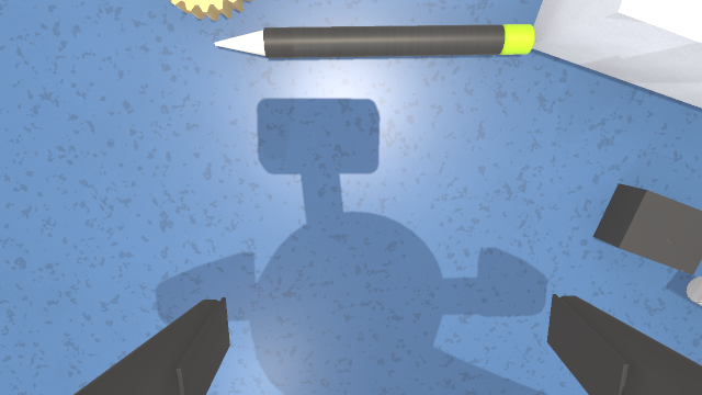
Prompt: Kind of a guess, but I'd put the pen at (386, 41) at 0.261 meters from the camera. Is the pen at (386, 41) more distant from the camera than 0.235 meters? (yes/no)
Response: no

